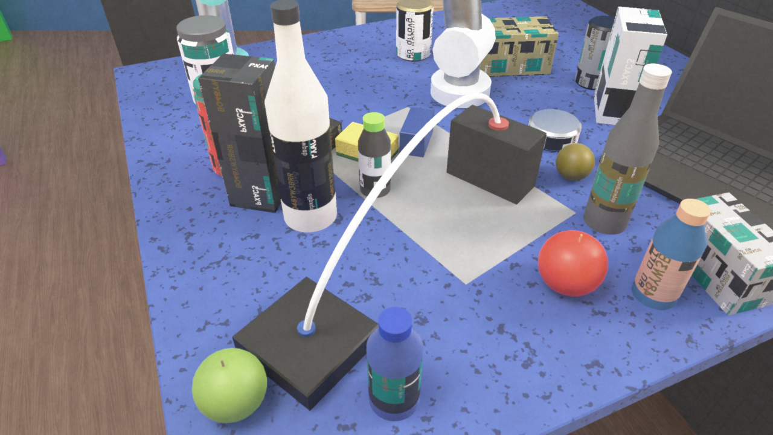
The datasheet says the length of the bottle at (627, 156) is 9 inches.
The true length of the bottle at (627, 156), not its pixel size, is 9 inches.
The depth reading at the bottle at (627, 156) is 26 inches.
